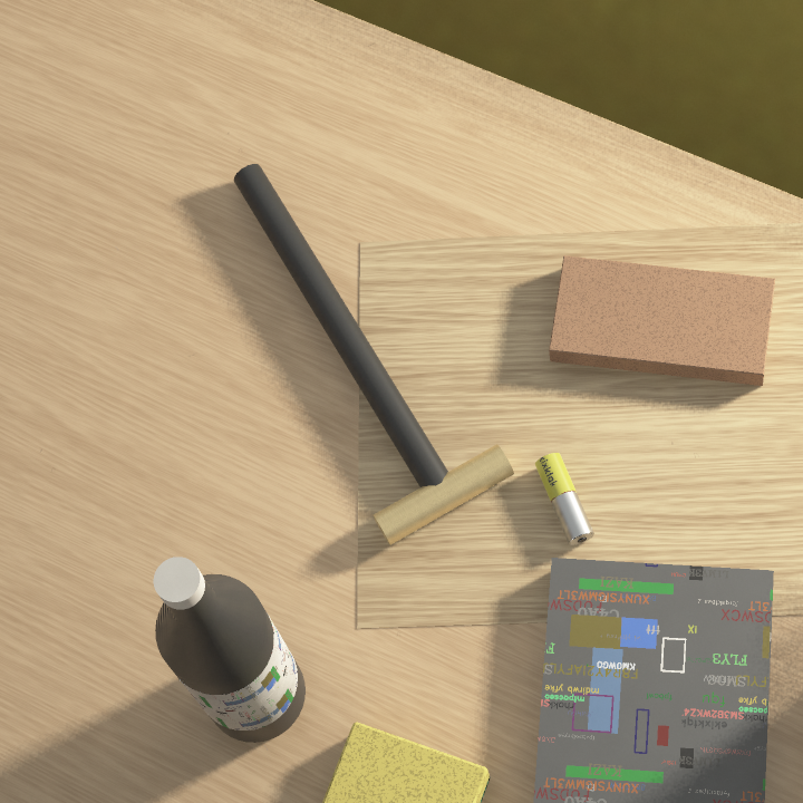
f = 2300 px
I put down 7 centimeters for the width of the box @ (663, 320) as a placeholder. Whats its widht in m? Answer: 0.09 meters
